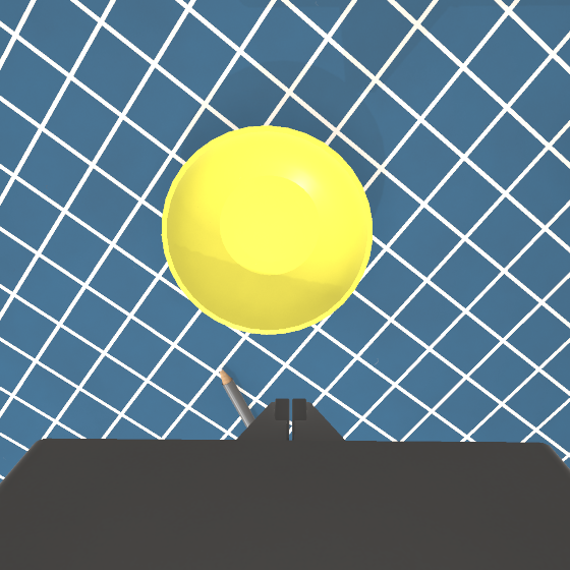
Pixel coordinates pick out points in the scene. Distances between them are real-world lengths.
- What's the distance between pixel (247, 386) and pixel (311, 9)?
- 251 mm or so.
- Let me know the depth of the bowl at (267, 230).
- 293 mm from the camera.
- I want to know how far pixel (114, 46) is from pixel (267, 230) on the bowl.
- I get 142 mm.
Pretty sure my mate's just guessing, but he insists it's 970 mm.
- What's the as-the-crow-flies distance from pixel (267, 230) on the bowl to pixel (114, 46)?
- My estimate is 142 mm.
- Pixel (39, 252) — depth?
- Pixel (39, 252) sits about 303 mm away.
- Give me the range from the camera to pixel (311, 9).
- I'd say 257 mm.
